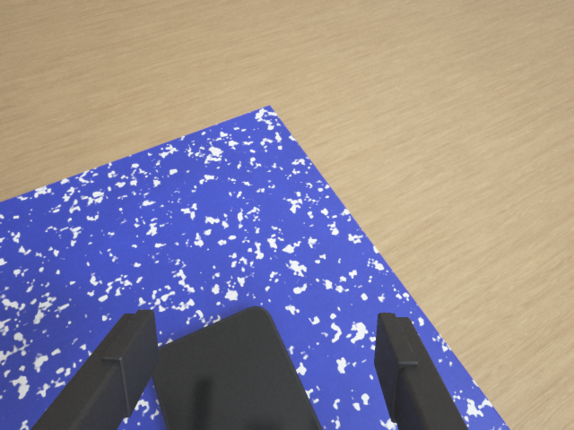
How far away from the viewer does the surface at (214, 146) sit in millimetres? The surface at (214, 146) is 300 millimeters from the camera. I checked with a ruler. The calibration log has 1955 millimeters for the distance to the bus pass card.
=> 300 millimeters
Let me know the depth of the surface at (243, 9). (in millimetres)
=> 1923 millimeters
